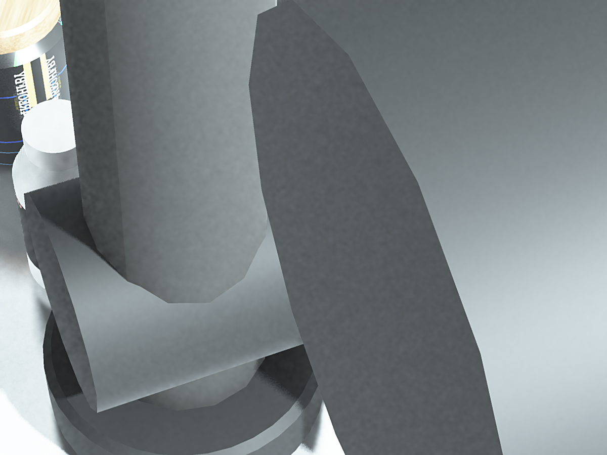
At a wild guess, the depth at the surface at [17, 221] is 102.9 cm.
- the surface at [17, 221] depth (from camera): 94.4 cm.
